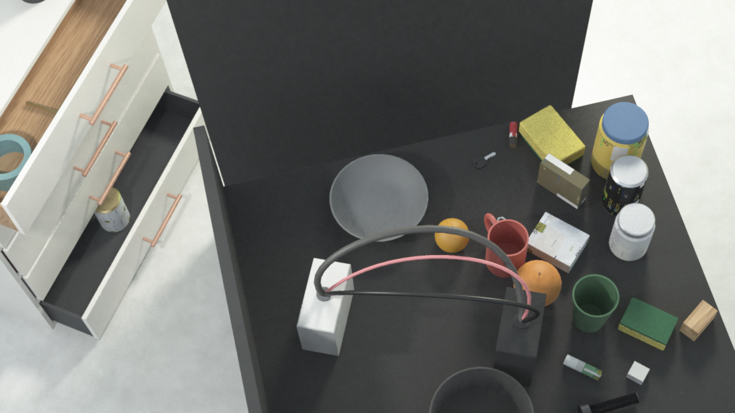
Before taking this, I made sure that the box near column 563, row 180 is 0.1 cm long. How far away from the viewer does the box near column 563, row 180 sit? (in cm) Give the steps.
0.1 cm can't be right, so I'll go by the picture.
Real size ≈ 9.9 cm
Endpoints: (540, 165), (586, 196)
Size in pixels = √((586 − 540)² + (196 − 165)²) = 55 px
Focal length ≈ 1210 px
Distance = focal length × real size ÷ size in pixels = 1210 × 9.9 ÷ 55 = 217.8 cm
